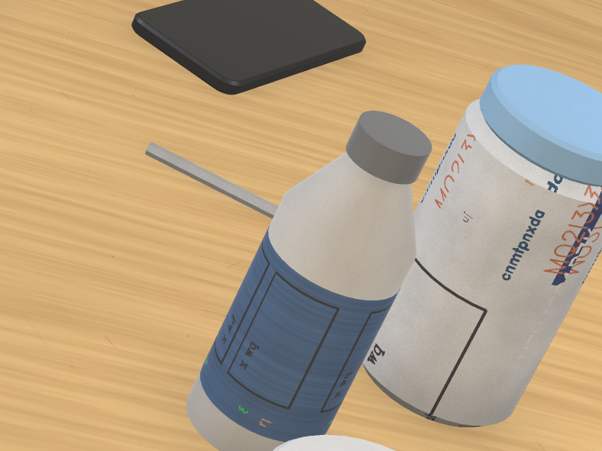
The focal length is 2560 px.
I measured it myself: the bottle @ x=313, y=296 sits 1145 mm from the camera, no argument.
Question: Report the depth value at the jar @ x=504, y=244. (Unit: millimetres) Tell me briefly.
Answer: 1233 mm from the camera.

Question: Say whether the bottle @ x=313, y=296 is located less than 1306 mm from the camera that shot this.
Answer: Yes.

